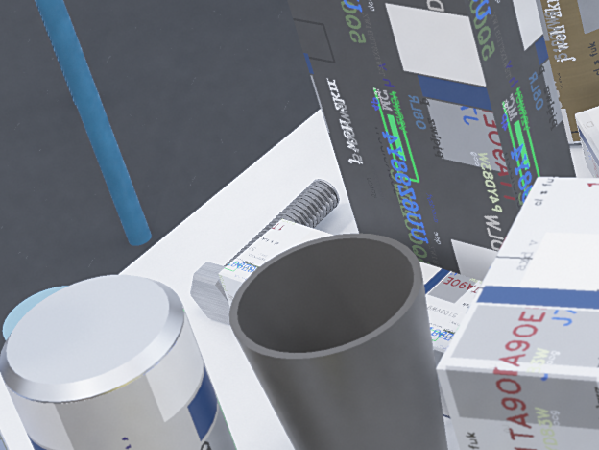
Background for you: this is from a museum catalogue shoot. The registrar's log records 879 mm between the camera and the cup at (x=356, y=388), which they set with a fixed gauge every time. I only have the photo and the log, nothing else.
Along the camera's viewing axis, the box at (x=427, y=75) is 951 mm out.
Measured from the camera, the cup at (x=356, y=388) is 879 mm away.
